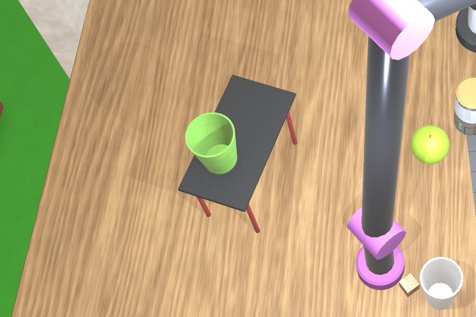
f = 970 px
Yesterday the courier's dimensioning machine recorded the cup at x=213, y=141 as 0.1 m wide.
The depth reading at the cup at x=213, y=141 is 1.6 m.
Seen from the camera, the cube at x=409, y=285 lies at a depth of 1.7 m.
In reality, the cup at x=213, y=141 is 0.1 m wide.
